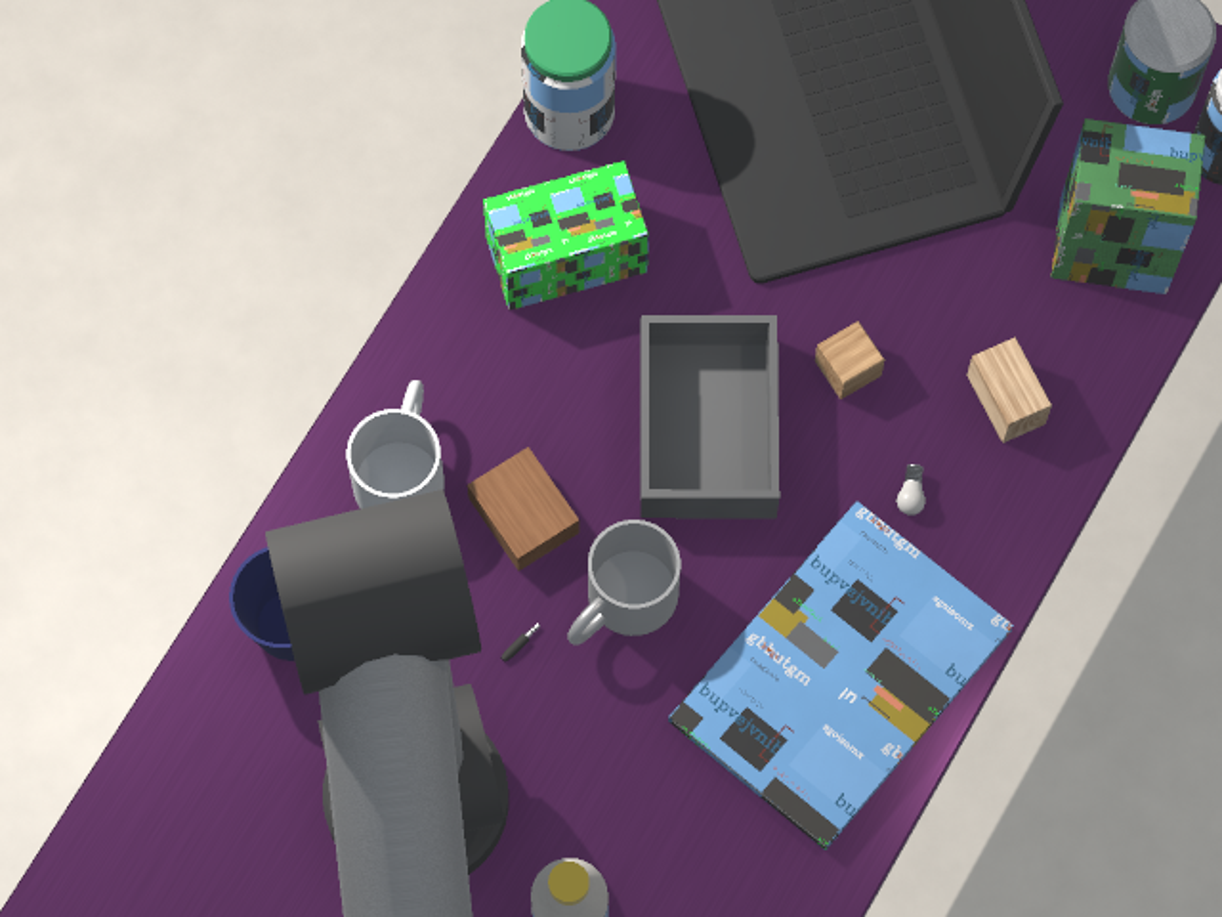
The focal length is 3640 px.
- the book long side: 0.24 meters
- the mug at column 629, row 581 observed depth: 2.89 meters
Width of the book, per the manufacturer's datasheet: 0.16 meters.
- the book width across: 0.16 meters
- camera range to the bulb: 2.94 meters
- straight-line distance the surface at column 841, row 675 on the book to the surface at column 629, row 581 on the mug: 0.19 meters
